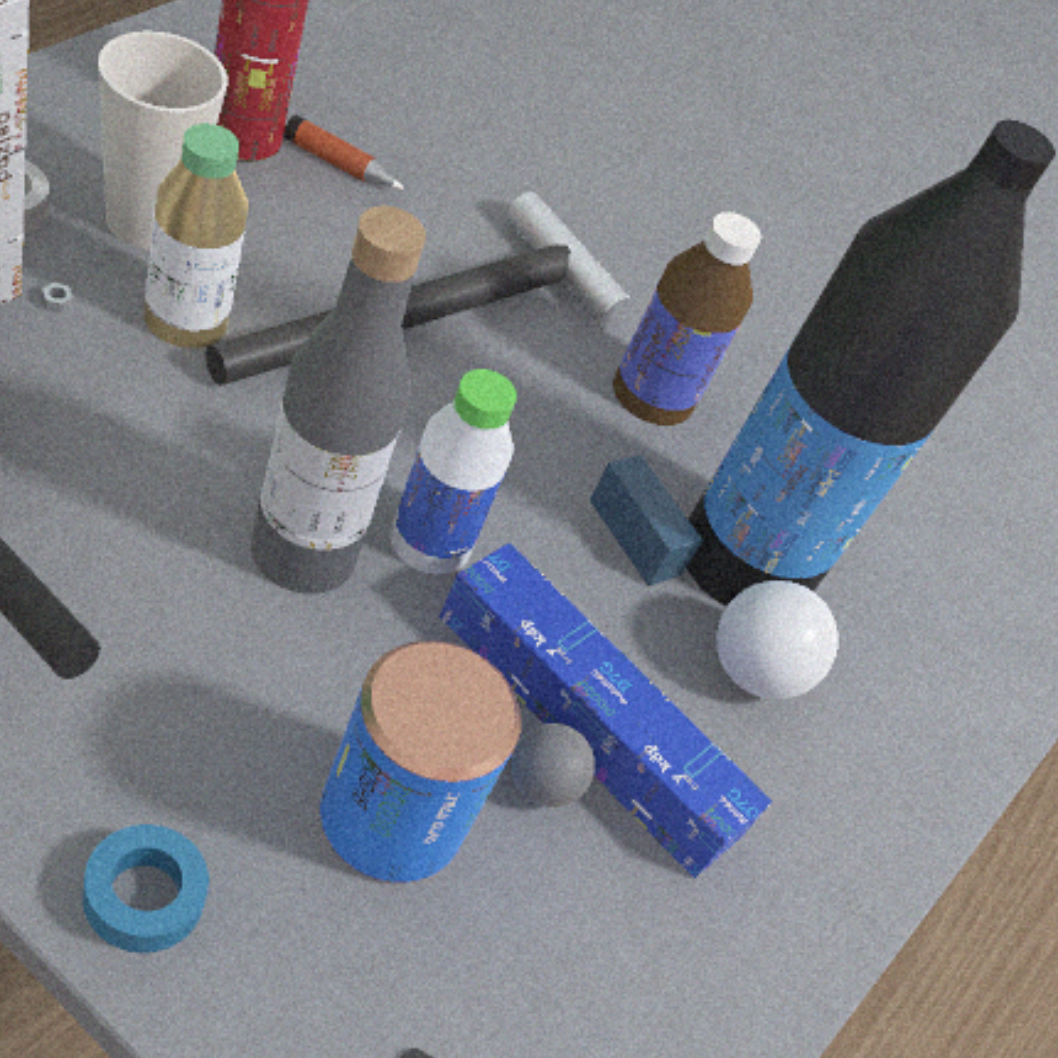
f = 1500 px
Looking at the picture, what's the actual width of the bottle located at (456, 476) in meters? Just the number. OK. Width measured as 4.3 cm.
0.043

